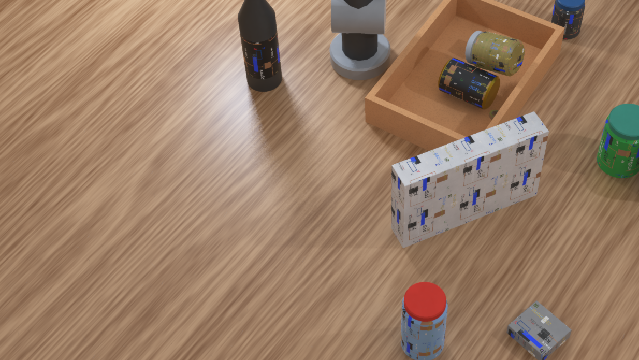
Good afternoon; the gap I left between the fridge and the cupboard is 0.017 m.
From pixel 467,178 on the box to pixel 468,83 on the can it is 0.31 m.
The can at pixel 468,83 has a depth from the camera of 2.2 m.
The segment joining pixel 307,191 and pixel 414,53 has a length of 0.39 m.
